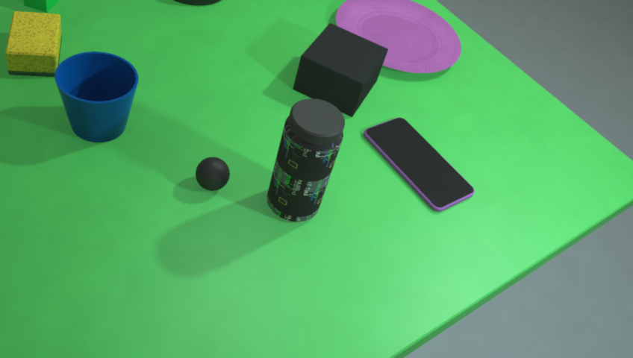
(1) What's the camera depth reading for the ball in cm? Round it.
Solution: 76 centimetres
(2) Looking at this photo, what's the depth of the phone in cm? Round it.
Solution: 88 centimetres
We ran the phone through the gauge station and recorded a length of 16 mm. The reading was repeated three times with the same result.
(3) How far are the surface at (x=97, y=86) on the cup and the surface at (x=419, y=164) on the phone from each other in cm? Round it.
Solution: 42 centimetres
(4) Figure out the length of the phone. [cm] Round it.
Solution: It looks closer to 16 centimetres, so I'd double-check that 16 mm.
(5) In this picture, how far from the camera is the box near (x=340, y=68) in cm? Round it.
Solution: 90 centimetres
